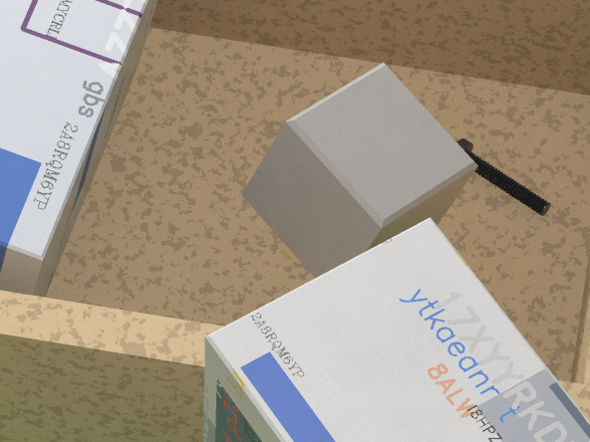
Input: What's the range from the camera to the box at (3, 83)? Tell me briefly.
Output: Approximately 0.946 m.
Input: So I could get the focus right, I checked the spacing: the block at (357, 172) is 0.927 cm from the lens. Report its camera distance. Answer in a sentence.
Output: I think there's been a mix-up: it looks like 0.927 m, not 0.927 cm.
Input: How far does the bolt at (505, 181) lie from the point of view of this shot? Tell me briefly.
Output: Maybe 1.047 m.
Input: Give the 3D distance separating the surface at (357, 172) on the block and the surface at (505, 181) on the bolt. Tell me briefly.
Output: 0.129 m or so.
